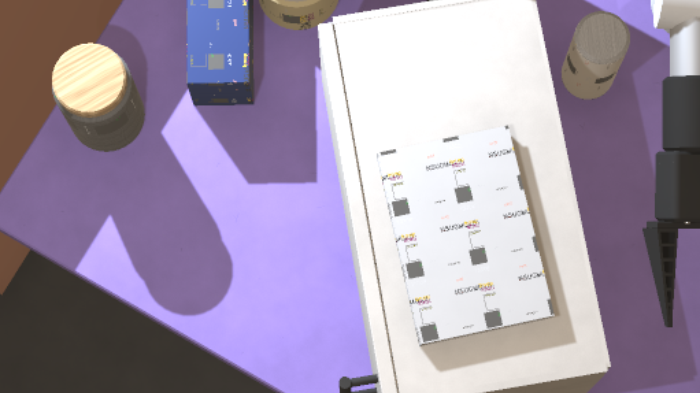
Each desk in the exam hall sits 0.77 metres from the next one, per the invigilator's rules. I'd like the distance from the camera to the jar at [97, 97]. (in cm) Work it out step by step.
Physical size ≈ 7.3 cm
Endpoints: (64, 114), (132, 80)
Apparent size = √((132 − 64)² + (114 − 80)²) = 76 px
Focal length ≈ 1910 px
Distance = focal length × physical size ÷ apparent size = 1910 × 7.3 ÷ 76 = 183.5 cm
